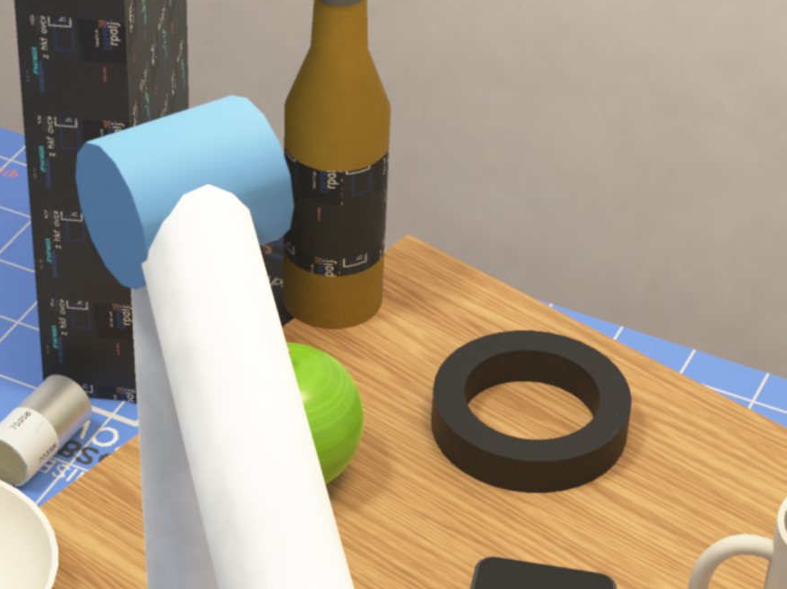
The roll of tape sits 131 cm from the camera.
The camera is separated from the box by 123 cm.
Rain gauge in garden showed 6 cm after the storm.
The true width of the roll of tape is 11 cm.
